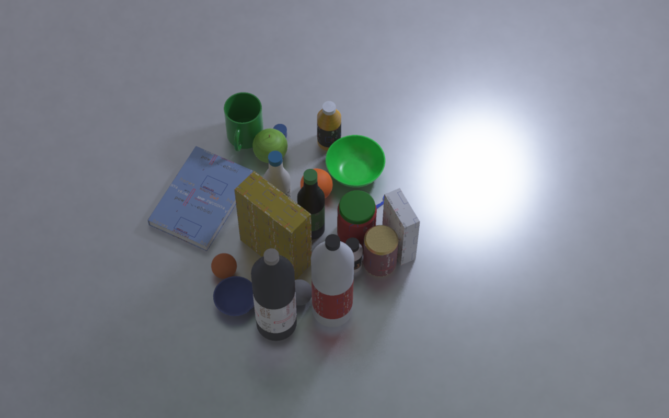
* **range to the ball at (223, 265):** 2.98 m
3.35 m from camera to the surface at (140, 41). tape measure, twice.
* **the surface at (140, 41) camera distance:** 3.35 m
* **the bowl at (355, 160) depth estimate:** 3.18 m
